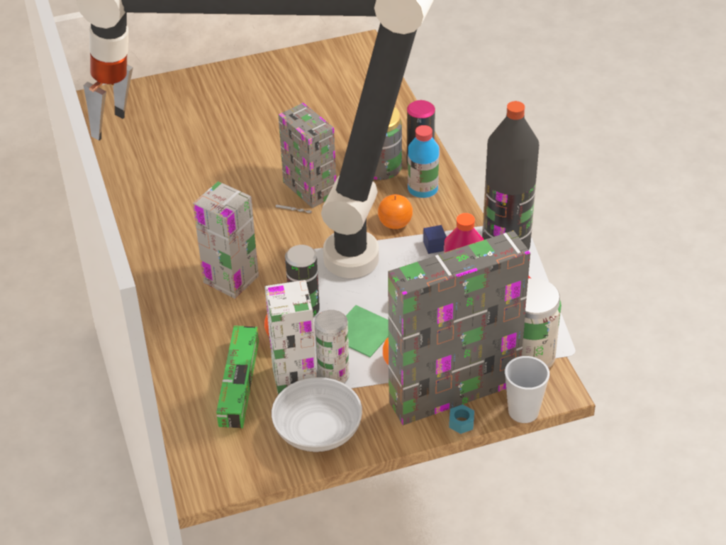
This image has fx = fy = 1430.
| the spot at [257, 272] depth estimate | 2.52 meters |
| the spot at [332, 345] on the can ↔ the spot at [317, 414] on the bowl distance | 0.12 meters |
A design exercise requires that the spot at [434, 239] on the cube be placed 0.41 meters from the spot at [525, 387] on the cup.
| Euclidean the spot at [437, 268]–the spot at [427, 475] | 1.07 meters |
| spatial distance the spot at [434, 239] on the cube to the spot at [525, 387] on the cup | 0.42 meters |
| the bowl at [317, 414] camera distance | 2.3 meters |
